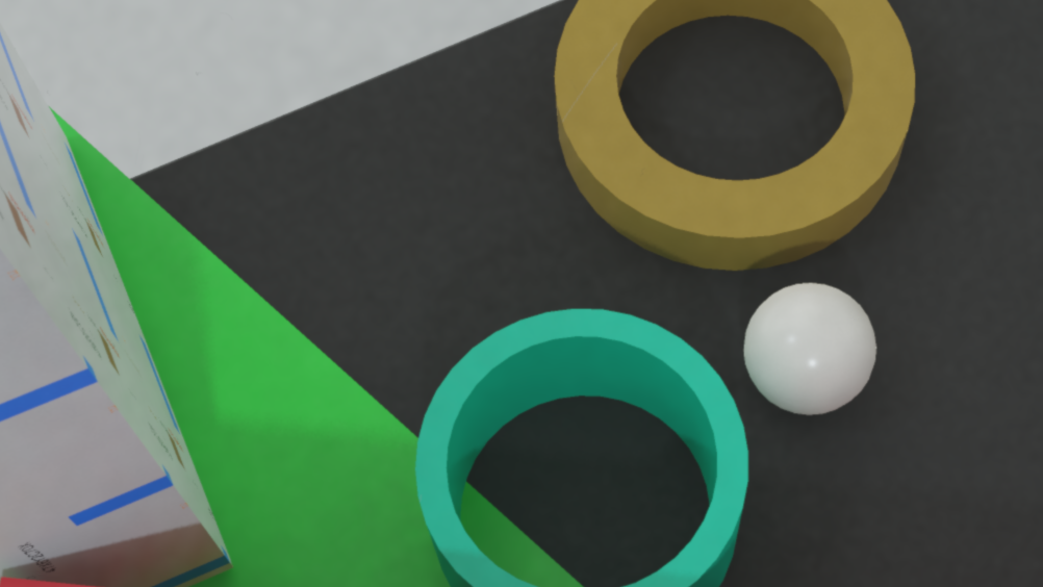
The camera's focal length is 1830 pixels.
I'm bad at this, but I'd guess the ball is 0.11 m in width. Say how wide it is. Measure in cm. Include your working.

Depth: about 54.4 cm
Opposite edges: (763, 395), (856, 302)
Size in the image = sqrt((856 - 763)^2 + (395 - 302)^2) = 132 px
Real size = depth * size in the image / focal length = 54.4 * 132 / 1830 = 3.9 cm
